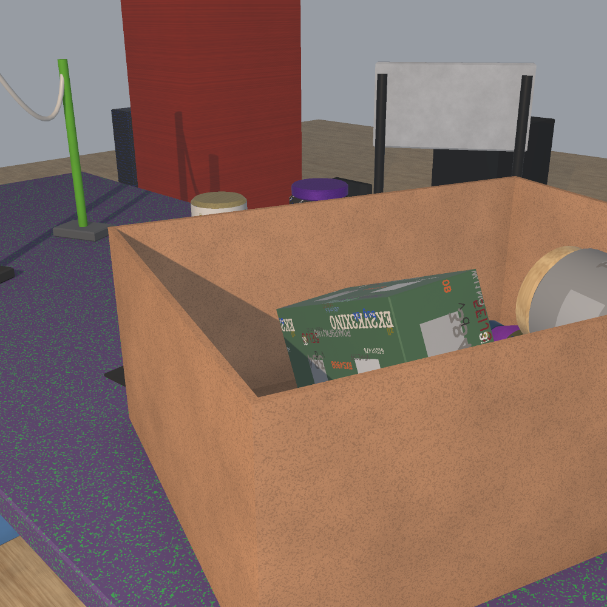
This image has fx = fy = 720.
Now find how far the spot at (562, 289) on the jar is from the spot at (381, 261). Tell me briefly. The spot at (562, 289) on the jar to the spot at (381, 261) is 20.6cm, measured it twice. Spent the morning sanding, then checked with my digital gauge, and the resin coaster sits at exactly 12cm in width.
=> 20.6cm
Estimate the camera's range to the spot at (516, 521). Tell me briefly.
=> That's 41.3cm.
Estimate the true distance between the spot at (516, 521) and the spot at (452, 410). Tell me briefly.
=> I get 10.2cm.
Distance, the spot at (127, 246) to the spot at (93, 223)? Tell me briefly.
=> 67cm
